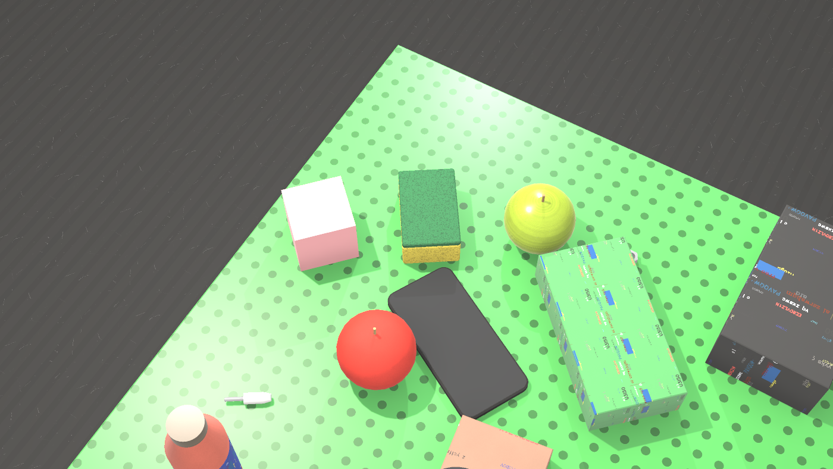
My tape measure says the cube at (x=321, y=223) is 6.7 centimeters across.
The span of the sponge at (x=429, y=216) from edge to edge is 6.3 centimeters.
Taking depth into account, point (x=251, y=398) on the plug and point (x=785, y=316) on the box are 54.1 centimeters apart.
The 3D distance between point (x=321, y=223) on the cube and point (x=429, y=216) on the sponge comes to 11.9 centimeters.
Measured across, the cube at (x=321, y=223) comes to 6.7 centimeters.
